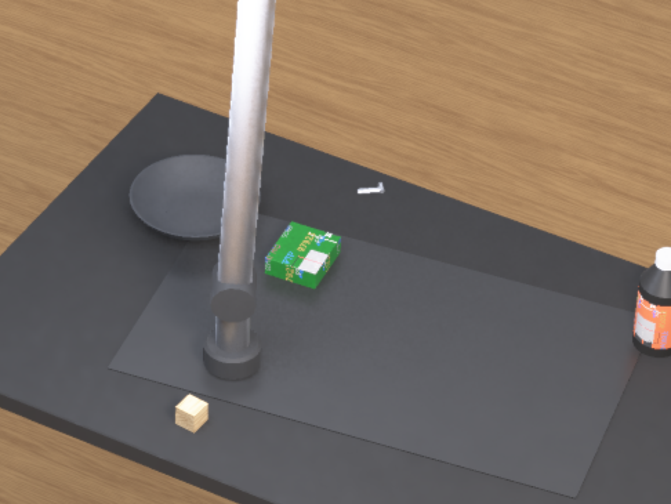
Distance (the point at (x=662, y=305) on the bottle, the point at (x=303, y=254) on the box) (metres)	0.47
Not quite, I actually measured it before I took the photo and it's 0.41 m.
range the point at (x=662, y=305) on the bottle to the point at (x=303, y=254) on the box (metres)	0.41
